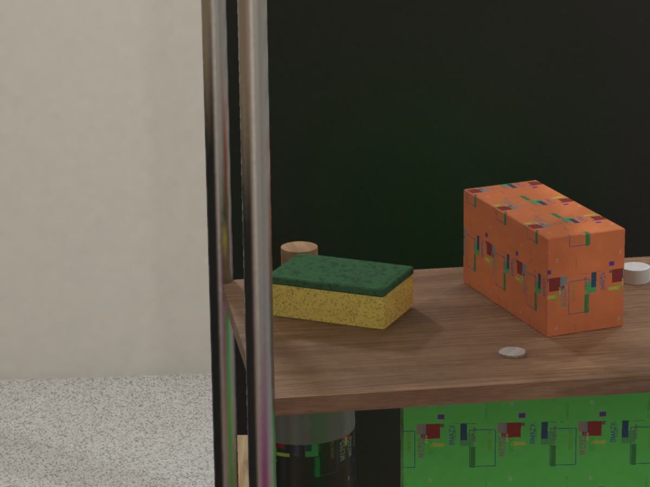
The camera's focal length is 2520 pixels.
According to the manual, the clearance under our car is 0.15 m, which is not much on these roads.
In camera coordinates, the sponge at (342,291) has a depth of 1.85 m.
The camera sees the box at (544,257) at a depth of 1.81 m.
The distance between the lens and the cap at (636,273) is 1.94 m.
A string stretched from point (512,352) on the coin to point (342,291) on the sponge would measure 0.14 m.
